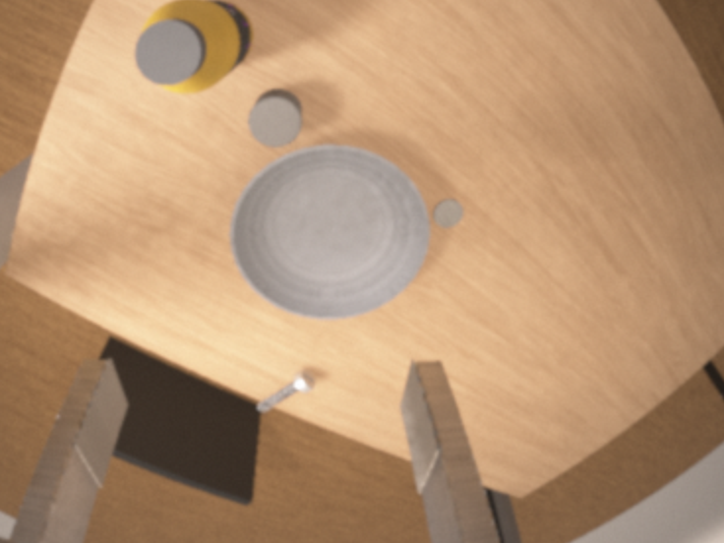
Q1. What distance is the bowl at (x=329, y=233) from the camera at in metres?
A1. about 0.337 metres

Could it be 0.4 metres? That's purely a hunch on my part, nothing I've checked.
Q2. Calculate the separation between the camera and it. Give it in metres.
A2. about 0.337 metres

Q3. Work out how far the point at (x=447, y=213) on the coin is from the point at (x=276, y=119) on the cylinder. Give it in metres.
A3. about 0.153 metres

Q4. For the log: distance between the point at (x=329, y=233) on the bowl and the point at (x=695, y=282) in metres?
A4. about 0.429 metres

